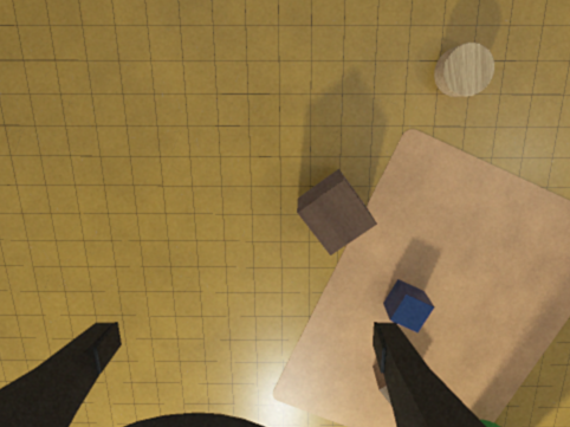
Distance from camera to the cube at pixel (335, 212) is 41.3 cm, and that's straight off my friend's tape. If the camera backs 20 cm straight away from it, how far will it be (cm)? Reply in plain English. Going by the figure you gave, it's 61.3 cm.
